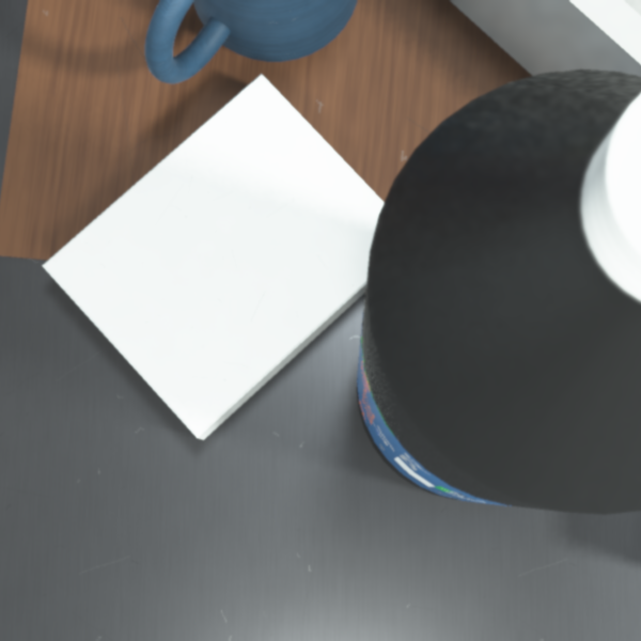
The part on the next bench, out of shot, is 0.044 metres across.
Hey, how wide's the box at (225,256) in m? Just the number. 0.113
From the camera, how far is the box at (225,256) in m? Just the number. 0.439
